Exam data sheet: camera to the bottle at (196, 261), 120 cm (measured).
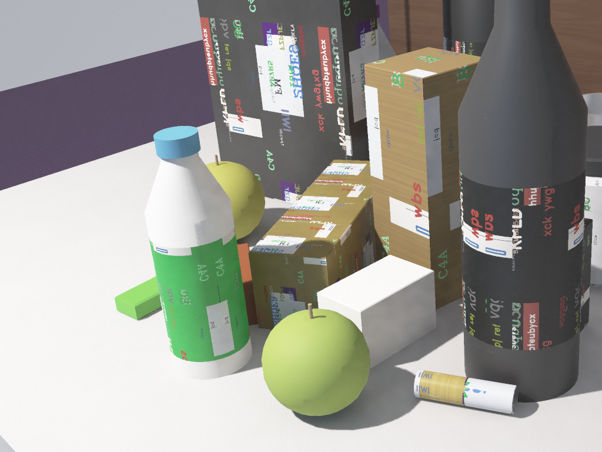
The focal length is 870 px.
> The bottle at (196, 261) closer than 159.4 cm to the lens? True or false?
True
